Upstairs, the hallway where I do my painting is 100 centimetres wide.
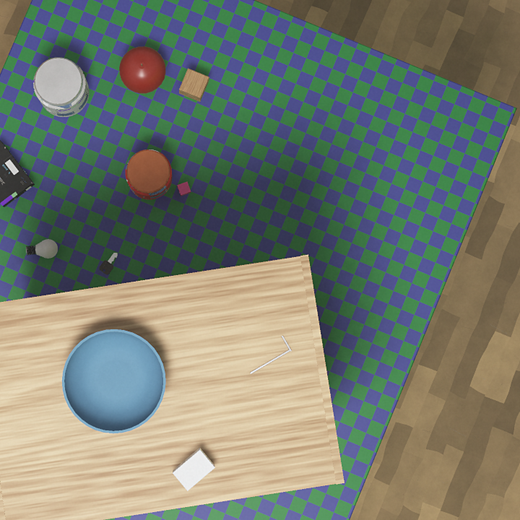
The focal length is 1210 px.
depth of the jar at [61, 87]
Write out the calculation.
Real size ≈ 8.3 cm
Edge pixels: (38, 98), (83, 75)
Size in pixels = √((83 - 38)² + (98 - 75)²) = 51 px
Depth = focal length · real size / size in pixels = 1210 · 8.3 / 51 = 196.9 cm
